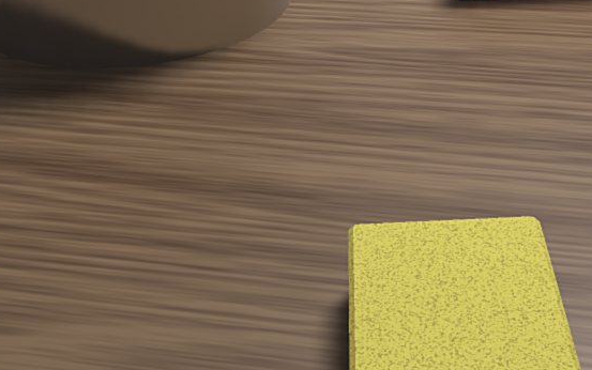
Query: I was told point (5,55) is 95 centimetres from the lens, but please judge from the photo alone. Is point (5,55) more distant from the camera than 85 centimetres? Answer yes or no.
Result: no
